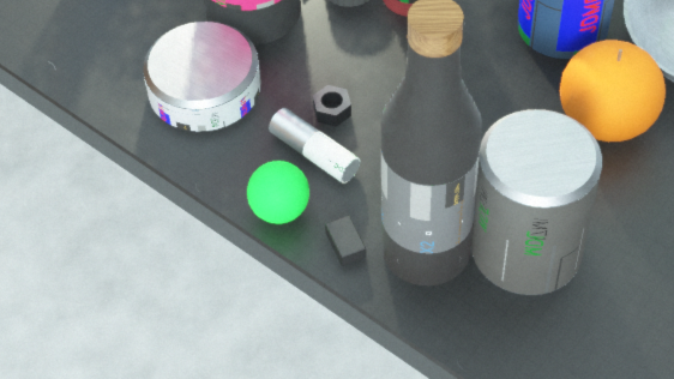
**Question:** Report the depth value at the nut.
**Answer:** 956 millimeters

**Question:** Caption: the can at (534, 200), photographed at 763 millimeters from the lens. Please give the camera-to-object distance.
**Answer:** 763 millimeters

